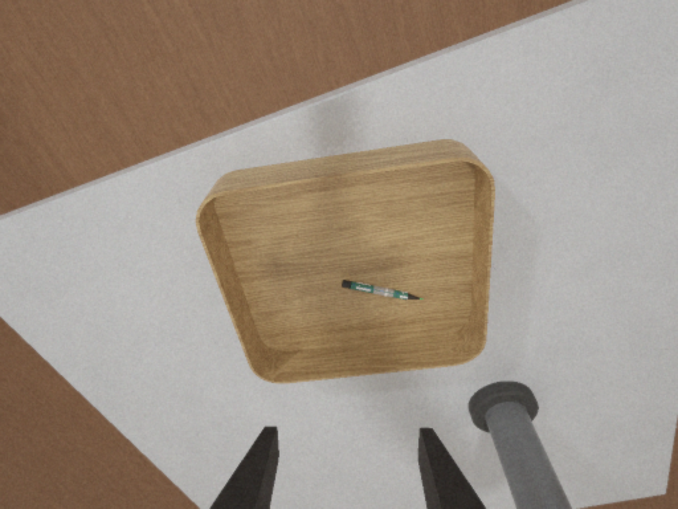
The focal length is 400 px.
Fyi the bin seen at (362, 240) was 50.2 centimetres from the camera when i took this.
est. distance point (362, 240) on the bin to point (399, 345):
17.8 centimetres
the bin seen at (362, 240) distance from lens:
50.2 centimetres
